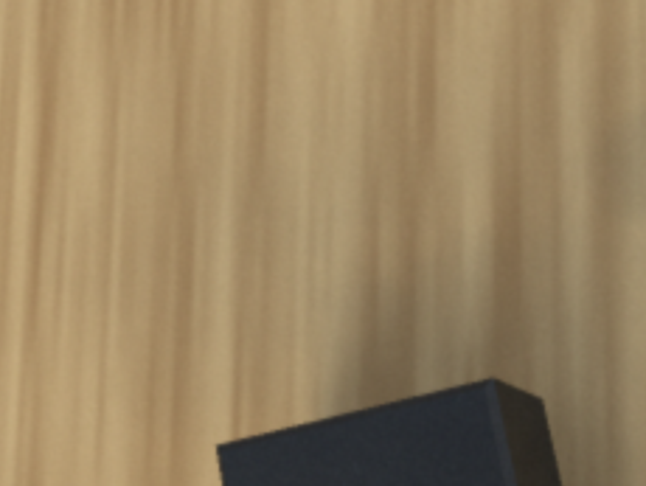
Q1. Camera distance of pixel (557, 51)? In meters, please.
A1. 0.187

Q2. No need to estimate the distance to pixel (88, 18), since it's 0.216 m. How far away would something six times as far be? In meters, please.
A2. 1.296

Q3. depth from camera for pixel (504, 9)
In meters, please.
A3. 0.191

